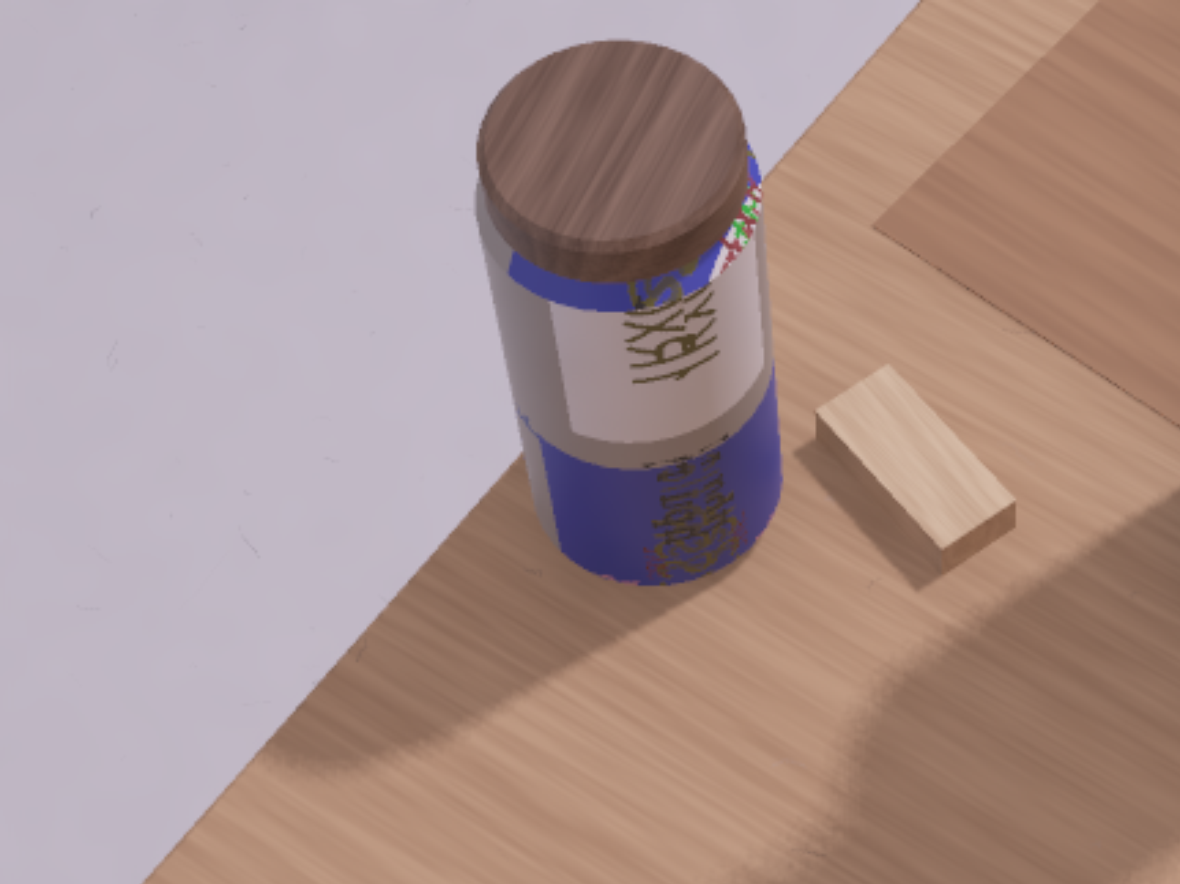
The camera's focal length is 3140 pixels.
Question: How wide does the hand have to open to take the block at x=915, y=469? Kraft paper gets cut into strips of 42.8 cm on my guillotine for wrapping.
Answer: 2.7 cm, roughly.

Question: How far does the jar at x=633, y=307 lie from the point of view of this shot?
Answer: Roughly 69.5 cm.

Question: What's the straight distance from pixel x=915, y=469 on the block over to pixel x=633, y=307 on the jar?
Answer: Roughly 13.1 cm.

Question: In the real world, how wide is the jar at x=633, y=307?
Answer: Something like 6.2 cm.

